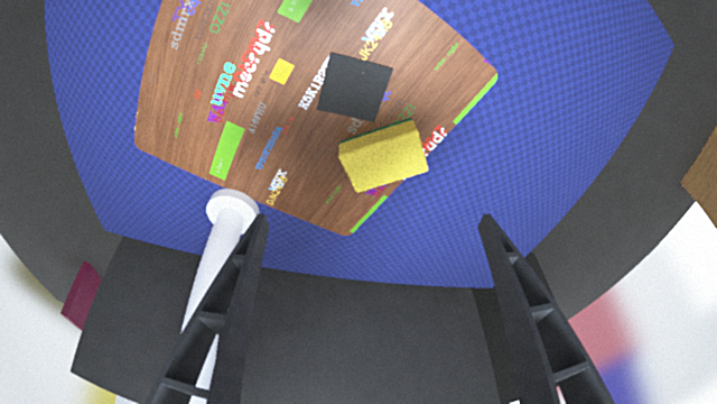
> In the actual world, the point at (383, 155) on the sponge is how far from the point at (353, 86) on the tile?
about 9.1 centimeters
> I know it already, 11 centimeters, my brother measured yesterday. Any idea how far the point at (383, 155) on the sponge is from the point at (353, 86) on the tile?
11 centimeters
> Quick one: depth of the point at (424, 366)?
about 70.4 centimeters
